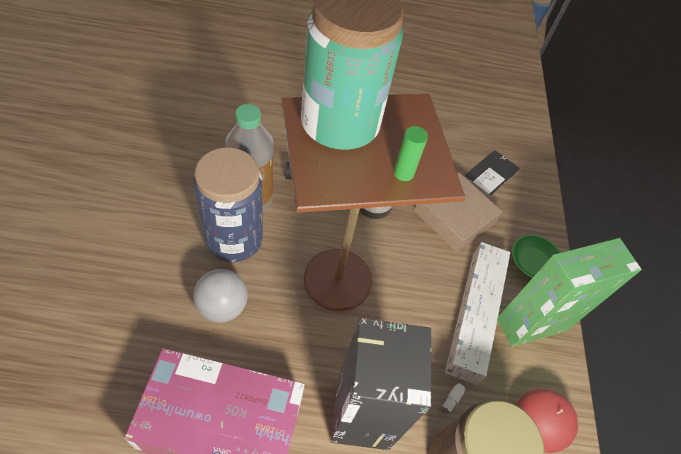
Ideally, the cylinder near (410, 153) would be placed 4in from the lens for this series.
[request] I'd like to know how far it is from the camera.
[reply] It's 17.9in away.
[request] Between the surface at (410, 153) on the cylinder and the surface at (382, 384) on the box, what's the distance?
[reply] About 7.9in.
